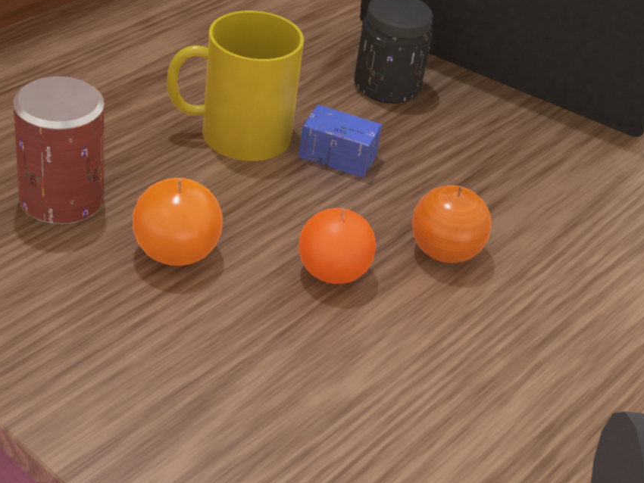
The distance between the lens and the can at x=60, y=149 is 97 cm.
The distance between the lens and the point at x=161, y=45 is 127 cm.
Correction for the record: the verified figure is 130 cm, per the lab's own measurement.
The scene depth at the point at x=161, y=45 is 130 cm.
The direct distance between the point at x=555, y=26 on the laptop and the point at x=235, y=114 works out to 36 cm.
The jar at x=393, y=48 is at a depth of 122 cm.
